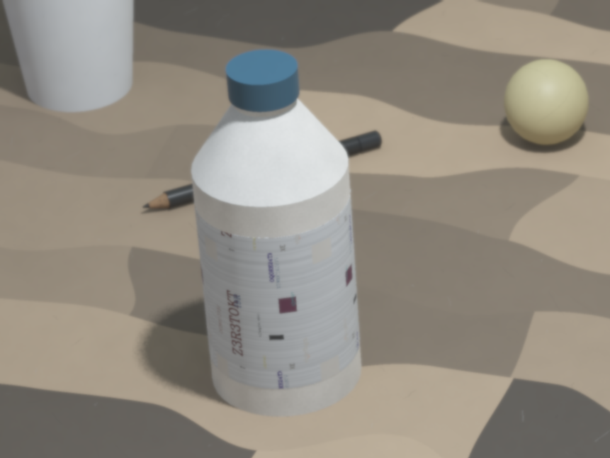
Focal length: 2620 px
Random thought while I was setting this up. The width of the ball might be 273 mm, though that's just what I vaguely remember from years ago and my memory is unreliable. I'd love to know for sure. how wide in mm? 42 mm.
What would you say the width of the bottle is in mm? 66 mm.
